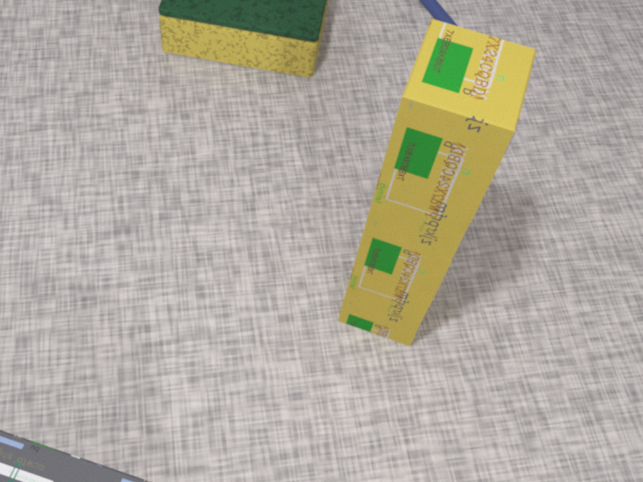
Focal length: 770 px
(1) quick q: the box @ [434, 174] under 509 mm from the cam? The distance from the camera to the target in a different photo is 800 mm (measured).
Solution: yes
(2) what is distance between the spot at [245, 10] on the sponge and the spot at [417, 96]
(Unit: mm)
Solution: 272 mm
